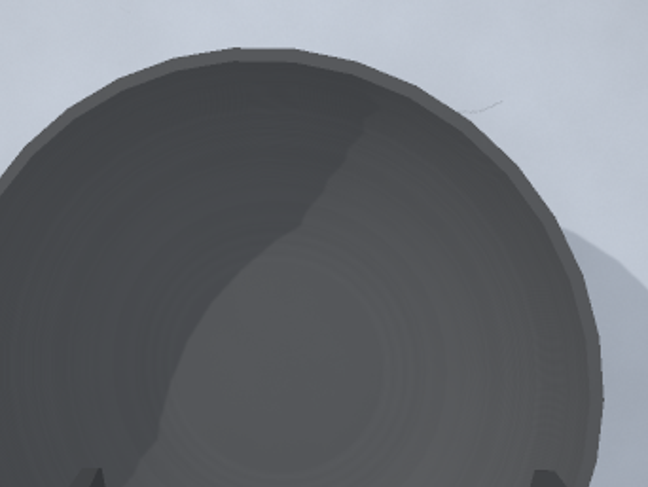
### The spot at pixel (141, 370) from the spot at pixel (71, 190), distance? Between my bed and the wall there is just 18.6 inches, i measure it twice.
Approximately 2.4 inches.

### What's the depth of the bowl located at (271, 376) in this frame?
Approximately 7.2 inches.

